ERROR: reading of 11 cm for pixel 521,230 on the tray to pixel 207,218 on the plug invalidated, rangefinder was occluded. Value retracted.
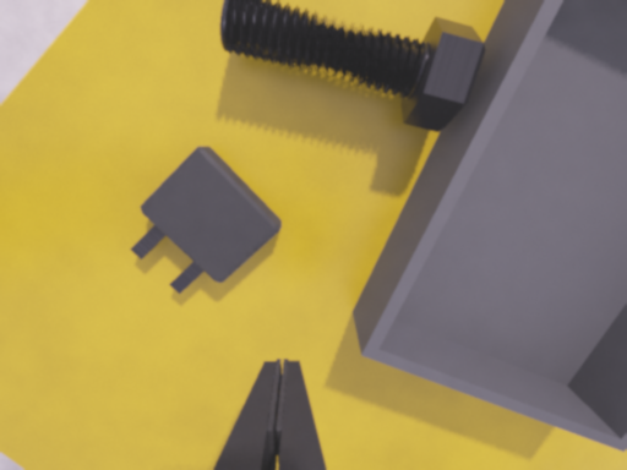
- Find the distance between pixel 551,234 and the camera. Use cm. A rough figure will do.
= 15
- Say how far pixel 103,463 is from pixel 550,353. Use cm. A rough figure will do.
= 24
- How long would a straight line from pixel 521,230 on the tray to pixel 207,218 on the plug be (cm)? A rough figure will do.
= 13
